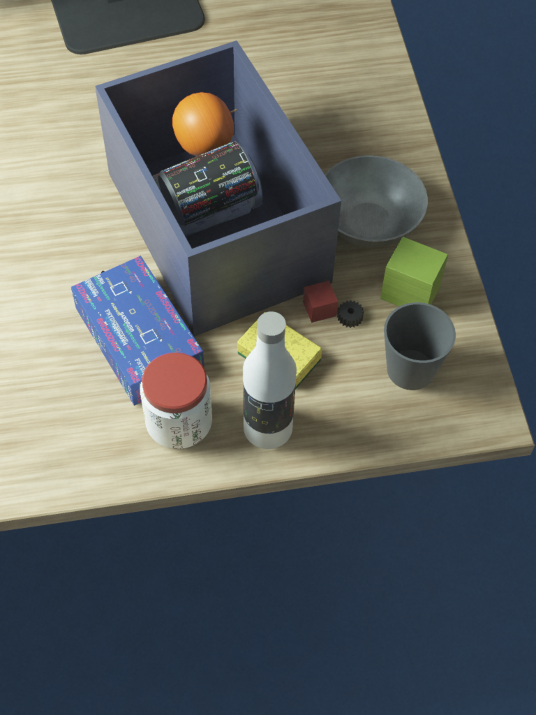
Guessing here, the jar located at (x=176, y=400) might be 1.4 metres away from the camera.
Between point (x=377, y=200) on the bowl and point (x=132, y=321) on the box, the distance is 0.4 metres.
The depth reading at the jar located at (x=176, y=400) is 1.26 metres.
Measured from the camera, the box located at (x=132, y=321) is 1.38 metres away.
